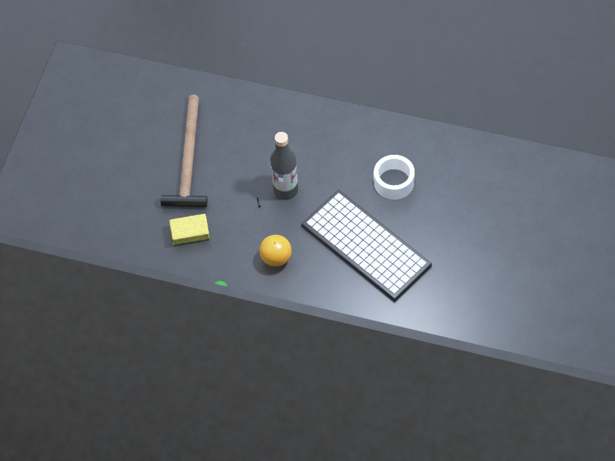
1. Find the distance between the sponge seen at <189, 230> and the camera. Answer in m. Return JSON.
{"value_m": 4.2}
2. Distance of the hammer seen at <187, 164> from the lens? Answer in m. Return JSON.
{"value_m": 4.31}
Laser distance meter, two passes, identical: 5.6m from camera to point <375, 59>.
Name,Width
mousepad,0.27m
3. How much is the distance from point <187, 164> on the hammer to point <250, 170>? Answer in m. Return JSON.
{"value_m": 0.15}
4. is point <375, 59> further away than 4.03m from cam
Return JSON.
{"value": true}
